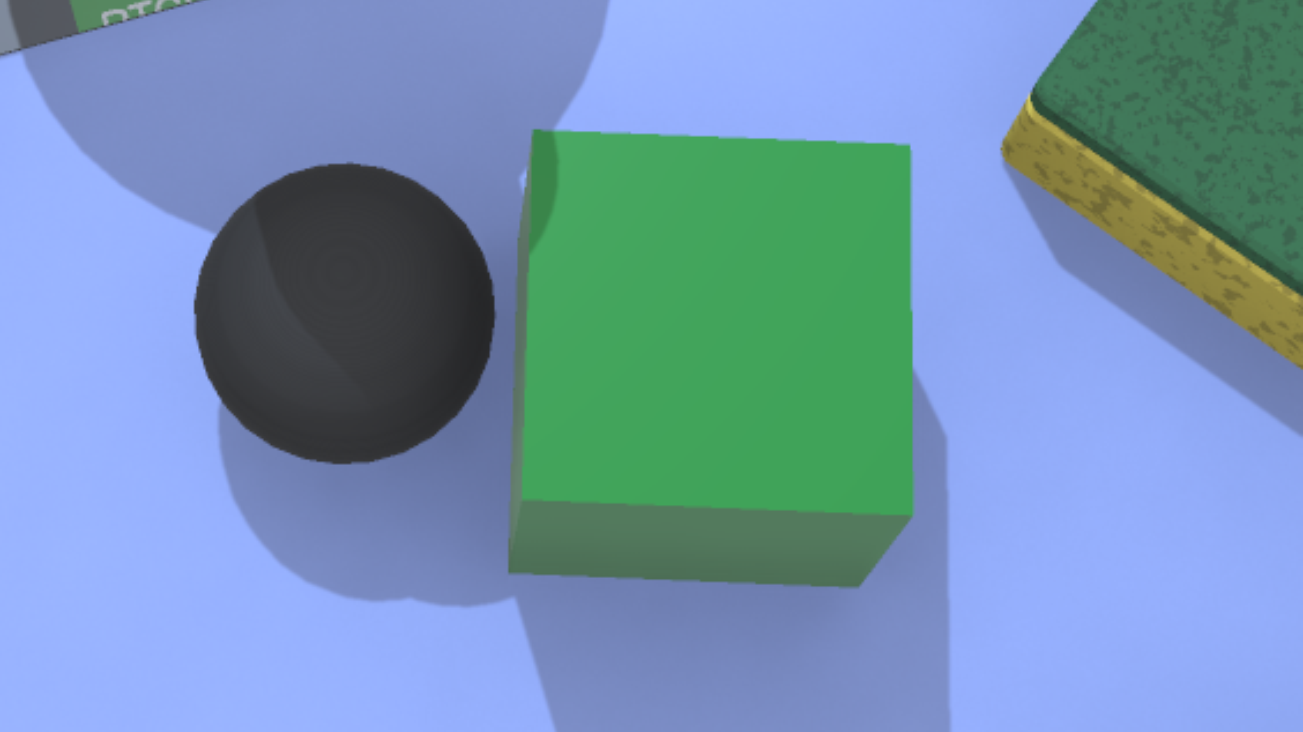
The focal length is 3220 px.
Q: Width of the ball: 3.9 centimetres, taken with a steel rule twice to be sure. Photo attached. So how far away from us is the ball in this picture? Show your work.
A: Real span = 3.9 cm (as stated)
Endpoints: (195, 314), (493, 314)
Apparent span = 493 − 195 = 298 px
Distance from the camera = focal length × real span / apparent span = 3220 × 3.9 / 298 = 42.1 cm
